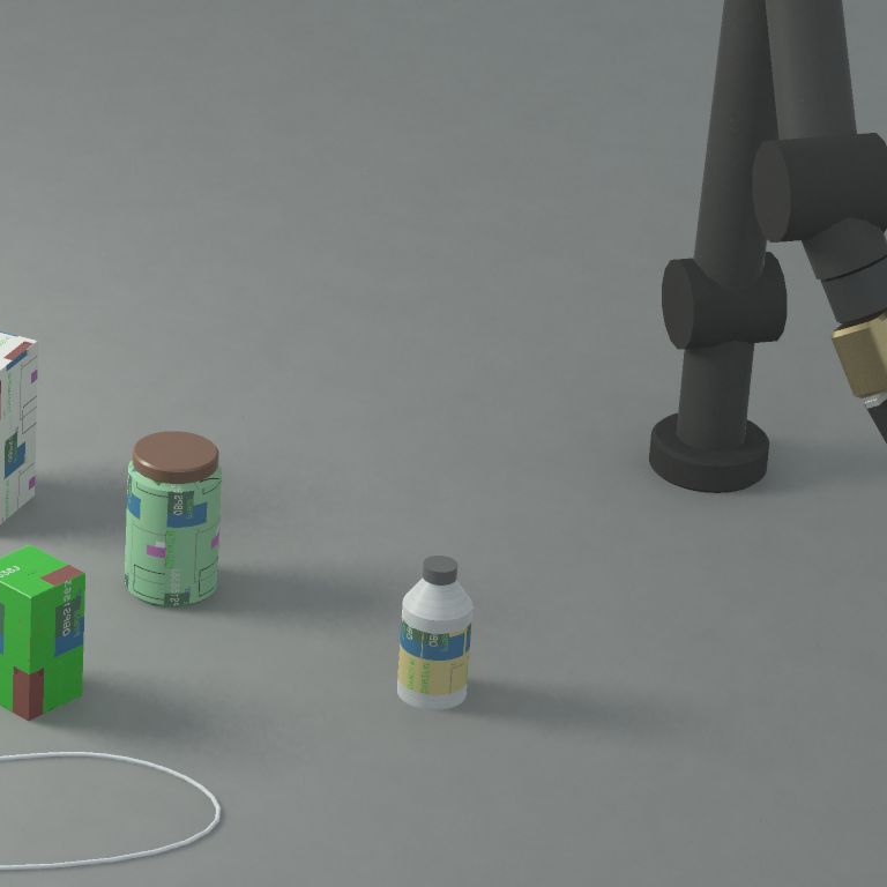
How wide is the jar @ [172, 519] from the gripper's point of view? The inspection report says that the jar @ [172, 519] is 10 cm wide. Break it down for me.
Physical size: about 10.0 cm (your figure)
No estimate is needed, so the answer is 10.0 cm.
